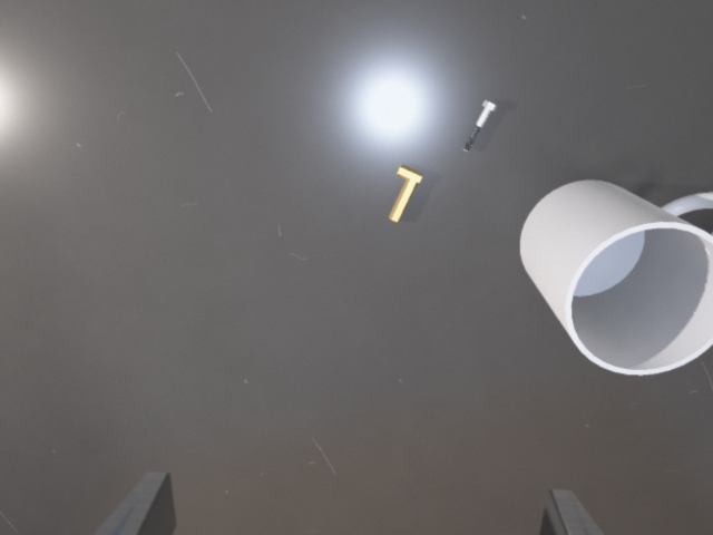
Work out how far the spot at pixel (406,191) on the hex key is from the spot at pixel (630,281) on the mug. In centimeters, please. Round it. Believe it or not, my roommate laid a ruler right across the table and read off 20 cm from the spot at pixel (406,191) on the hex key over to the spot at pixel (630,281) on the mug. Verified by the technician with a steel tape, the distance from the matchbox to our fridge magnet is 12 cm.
20
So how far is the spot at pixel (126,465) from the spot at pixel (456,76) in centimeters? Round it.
49
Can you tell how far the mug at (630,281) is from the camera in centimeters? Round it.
46
